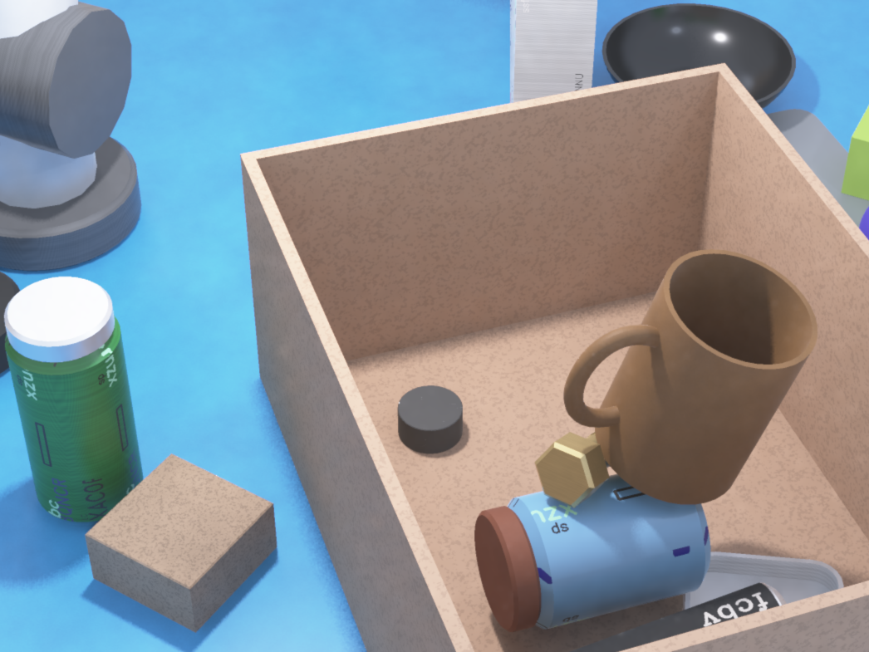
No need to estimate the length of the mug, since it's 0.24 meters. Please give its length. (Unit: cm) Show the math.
Physical span = 24.0 cm (from the question)
There's nothing to calculate: the length is 24.0 cm.
